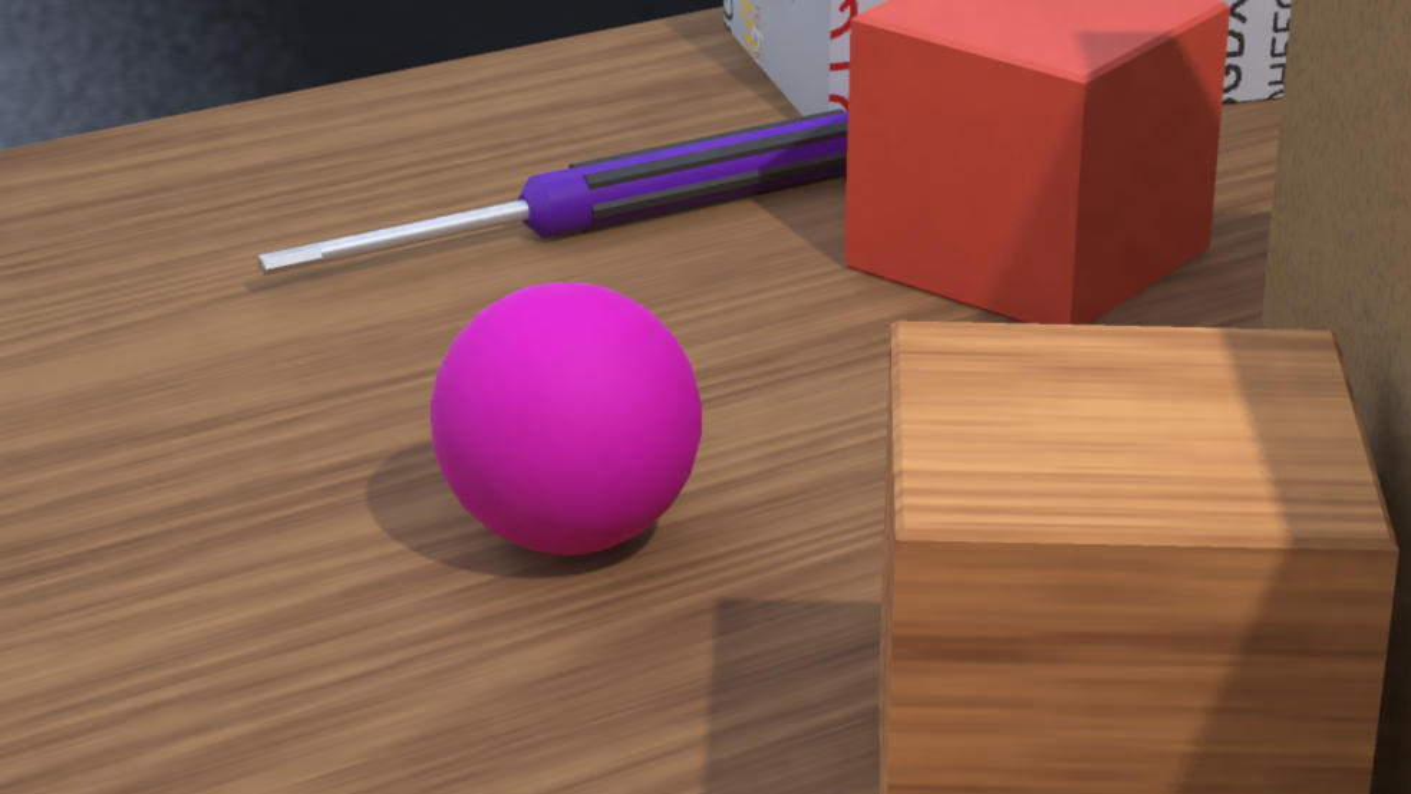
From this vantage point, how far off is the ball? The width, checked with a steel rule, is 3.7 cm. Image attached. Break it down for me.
True size: about 3.7 cm (as stated)
Endpoints: (431, 418), (701, 418)
Size in pixels = 701 - 431 = 270 px
Focal length: about 3360 px
Depth = focal length * true size / size in pixels = 3360 * 3.7 / 270 = 46.0 cm
